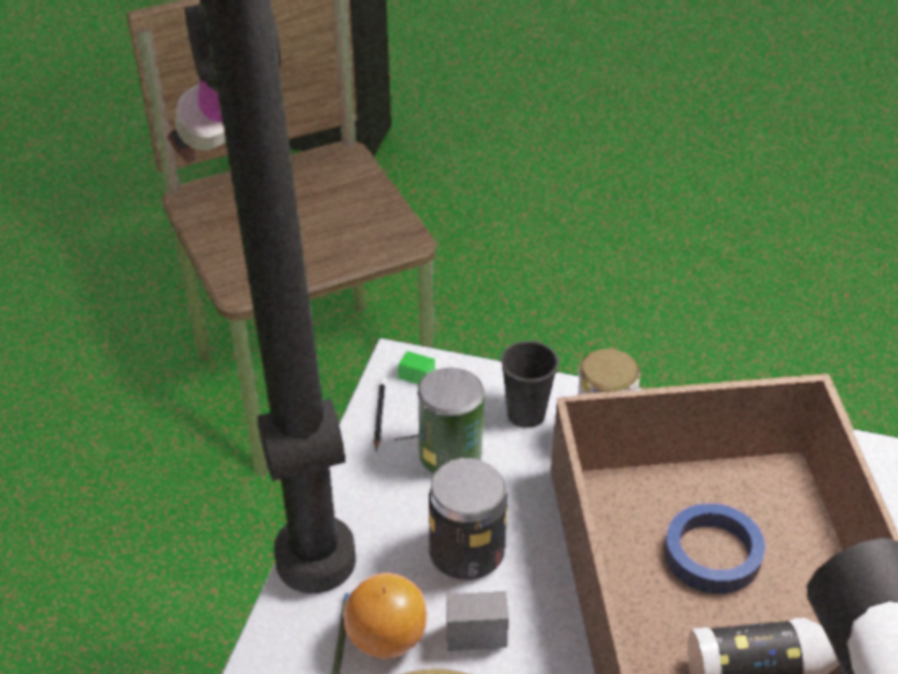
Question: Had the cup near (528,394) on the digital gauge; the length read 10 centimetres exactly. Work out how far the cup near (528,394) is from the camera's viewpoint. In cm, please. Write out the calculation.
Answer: Physical size = 10.0 cm, as given
Endpoints: (529, 341), (529, 428)
Size in the image = 428 − 341 = 87 px
Focal length ≈ 1300 px
Depth = focal length × physical size ÷ size in the image = 1300 × 10.0 ÷ 87 = 149.4 cm
